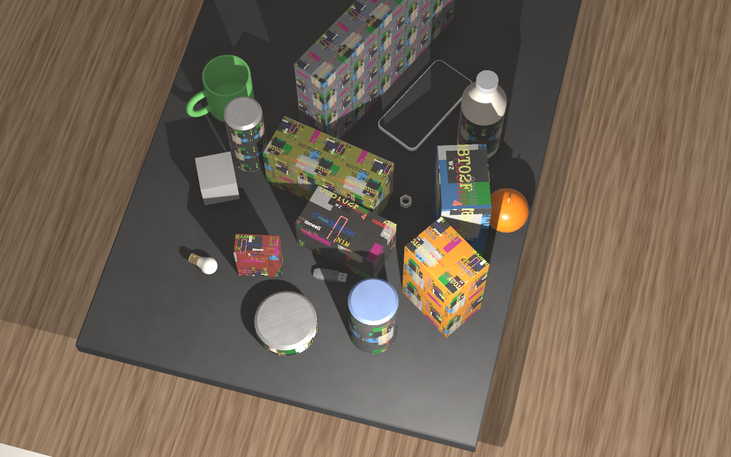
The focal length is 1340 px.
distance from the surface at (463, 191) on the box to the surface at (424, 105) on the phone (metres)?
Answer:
0.28 m.
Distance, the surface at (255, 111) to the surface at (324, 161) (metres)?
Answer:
0.12 m.
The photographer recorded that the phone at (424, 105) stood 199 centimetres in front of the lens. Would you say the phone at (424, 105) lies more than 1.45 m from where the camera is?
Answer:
Yes.
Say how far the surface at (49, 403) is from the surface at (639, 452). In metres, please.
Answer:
1.15 m.
